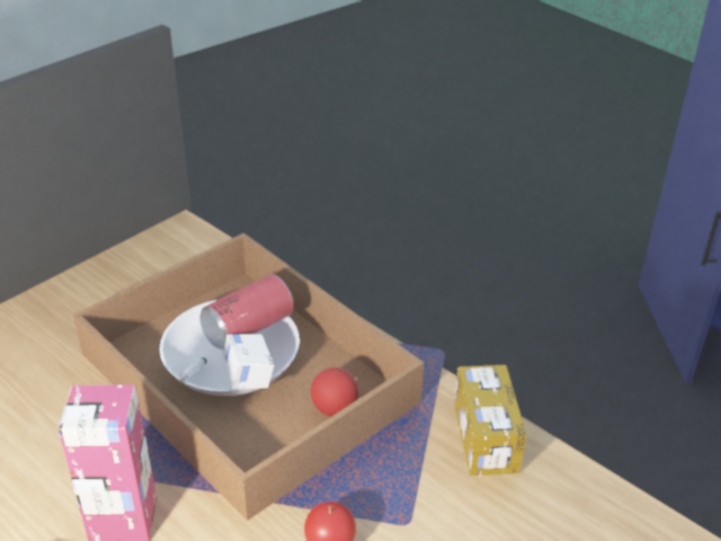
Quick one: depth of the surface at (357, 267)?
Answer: 271 cm, roughly.
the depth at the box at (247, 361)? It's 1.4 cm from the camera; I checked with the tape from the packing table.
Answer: That 1.4 cm doesn't fit this picture. I'd estimate 121.8 cm.
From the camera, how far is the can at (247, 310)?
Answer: 128.3 cm, roughly.
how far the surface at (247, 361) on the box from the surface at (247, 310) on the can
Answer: ~9.1 cm
